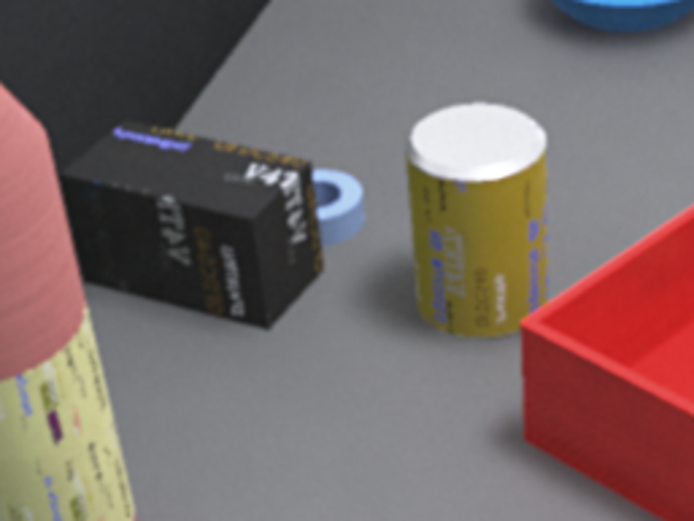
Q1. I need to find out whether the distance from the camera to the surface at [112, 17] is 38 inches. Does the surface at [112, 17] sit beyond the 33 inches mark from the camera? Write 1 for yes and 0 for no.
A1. 1

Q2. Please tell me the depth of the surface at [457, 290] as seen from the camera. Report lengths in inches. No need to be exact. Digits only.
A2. 35

